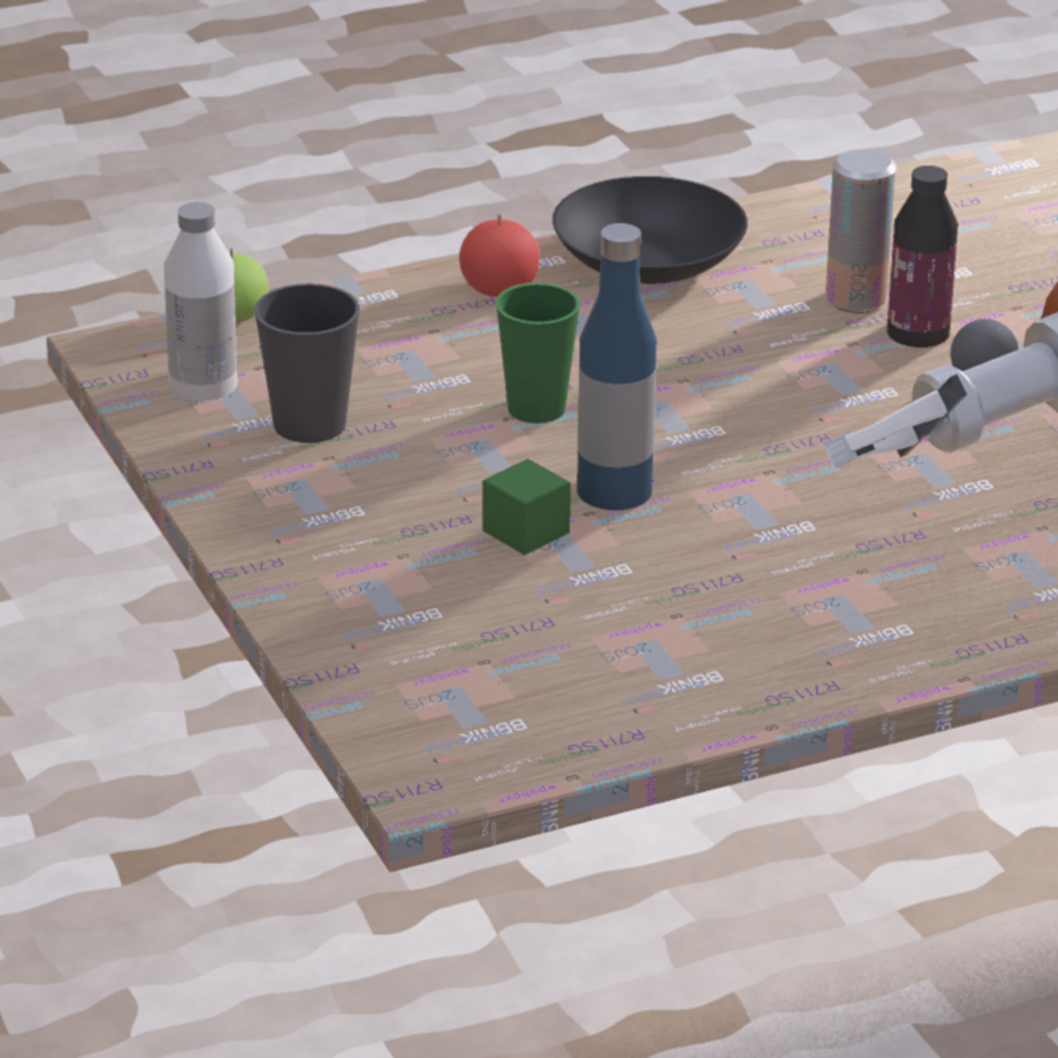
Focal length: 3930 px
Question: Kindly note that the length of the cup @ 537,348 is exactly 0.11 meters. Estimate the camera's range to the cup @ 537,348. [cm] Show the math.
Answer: Real size = 11.0 cm (your figure)
Edges: (538, 283), (538, 422)
Size in pixels = 422 - 283 = 139 px
Distance from the camera = focal length * real size / size in pixels = 3930 * 11.0 / 139 = 311.0 cm
